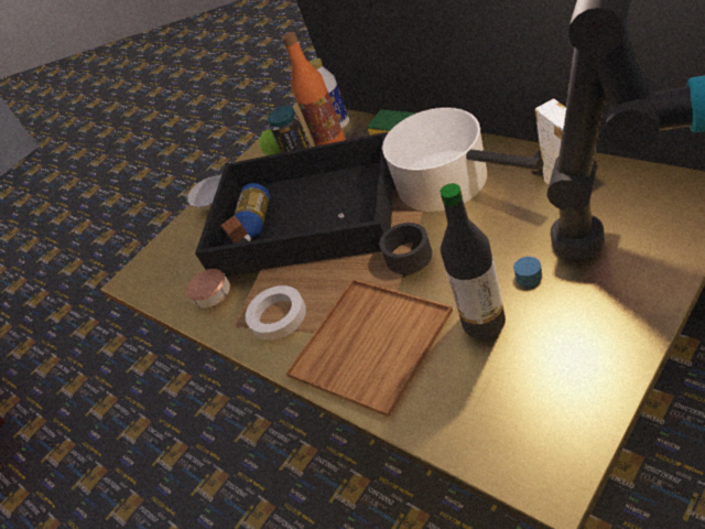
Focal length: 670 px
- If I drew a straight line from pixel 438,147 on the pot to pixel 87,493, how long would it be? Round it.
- ~138 cm
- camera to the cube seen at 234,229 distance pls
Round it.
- Approximately 141 cm.
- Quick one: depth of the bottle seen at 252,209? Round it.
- Close to 148 cm.
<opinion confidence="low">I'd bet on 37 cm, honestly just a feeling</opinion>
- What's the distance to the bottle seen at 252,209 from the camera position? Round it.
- Roughly 148 cm.
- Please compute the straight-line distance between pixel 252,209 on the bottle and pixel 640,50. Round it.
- My estimate is 85 cm.
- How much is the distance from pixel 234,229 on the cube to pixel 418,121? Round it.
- They're about 46 cm apart.
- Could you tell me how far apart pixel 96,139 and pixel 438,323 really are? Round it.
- approx 278 cm
